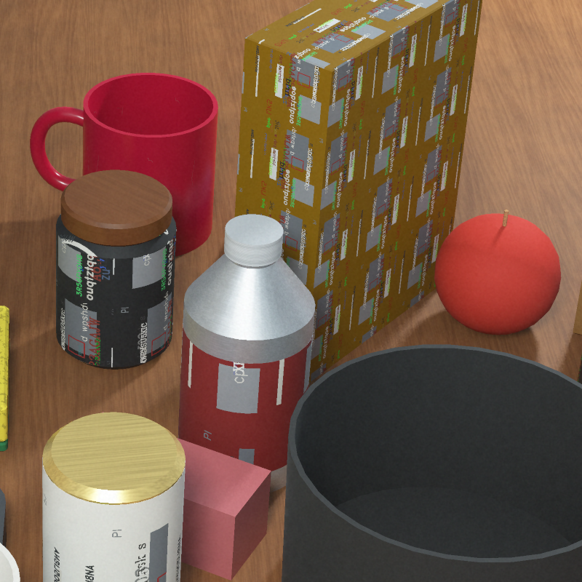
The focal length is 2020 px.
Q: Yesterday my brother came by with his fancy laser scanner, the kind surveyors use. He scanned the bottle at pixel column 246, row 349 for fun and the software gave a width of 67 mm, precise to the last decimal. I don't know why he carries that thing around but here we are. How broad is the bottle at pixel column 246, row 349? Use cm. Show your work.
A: Physical size = 6.7 cm (from the question)
Answer: 6.7 cm
